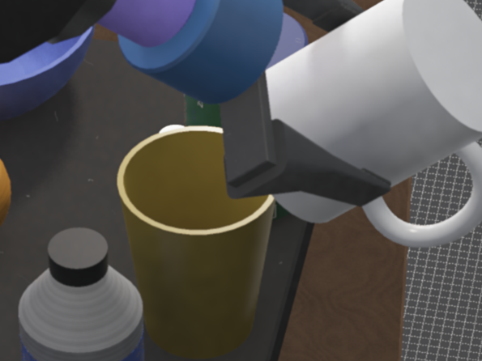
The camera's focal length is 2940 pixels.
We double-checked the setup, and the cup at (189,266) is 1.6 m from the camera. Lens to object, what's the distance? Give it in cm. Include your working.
Depth ~ 160.0 cm, as given
Answer: 160.0 cm
